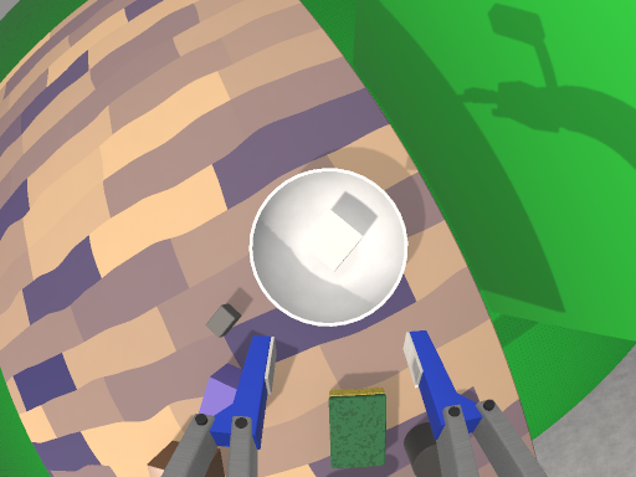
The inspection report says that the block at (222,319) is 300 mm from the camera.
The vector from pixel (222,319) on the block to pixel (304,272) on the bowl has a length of 98 mm.
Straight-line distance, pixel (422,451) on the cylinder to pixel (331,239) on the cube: 231 mm.
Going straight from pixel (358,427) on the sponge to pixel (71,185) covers 500 mm.
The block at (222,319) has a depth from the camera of 300 mm.
